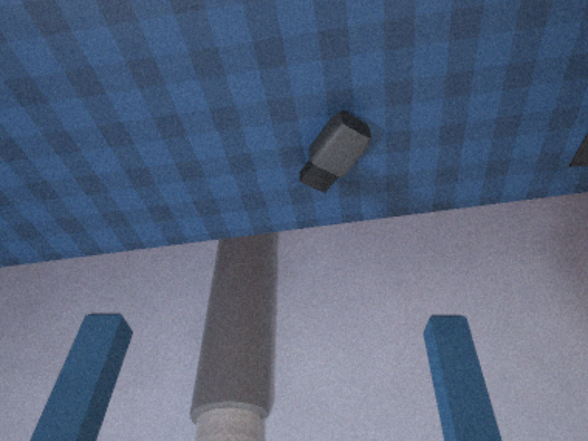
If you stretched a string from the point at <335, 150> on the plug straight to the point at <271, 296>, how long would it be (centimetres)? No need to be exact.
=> ~39 cm
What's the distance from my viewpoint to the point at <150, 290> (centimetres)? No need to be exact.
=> ~63 cm
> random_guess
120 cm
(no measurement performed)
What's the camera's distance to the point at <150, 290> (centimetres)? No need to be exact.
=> ~63 cm
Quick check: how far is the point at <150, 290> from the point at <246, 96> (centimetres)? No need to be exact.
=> ~50 cm
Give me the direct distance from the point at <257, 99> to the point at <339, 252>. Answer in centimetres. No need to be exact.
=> ~44 cm
